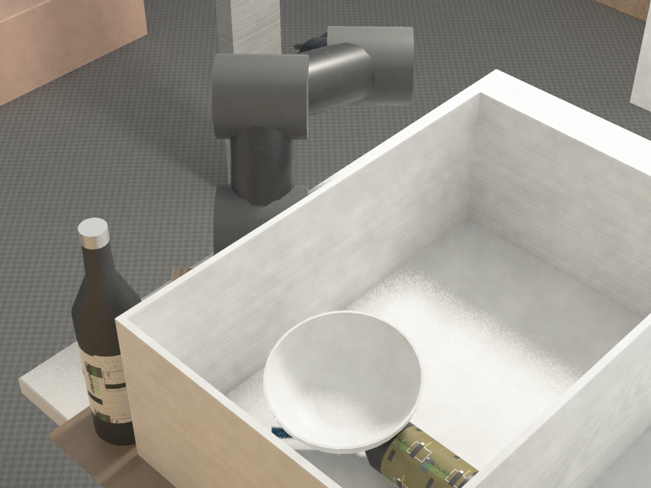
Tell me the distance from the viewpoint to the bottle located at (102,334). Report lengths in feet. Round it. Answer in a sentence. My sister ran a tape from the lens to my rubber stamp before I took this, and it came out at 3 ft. Measured from the camera, the bottle located at (102,334) is 4 ft away.
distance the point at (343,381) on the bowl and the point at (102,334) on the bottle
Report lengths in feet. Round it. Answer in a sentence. The vector from the point at (343,381) on the bowl to the point at (102,334) on the bottle has a length of 1 ft.
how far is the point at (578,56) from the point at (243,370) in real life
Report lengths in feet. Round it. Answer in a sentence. The segment joining the point at (243,370) and the point at (578,56) has a length of 8 ft.
